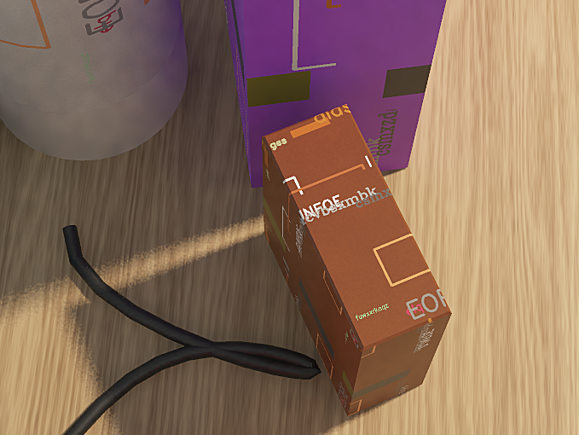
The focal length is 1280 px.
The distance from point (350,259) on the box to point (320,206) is 0.019 meters.
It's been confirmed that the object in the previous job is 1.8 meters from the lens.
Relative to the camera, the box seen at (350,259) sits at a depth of 0.374 meters.
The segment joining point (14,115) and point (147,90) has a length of 0.05 meters.
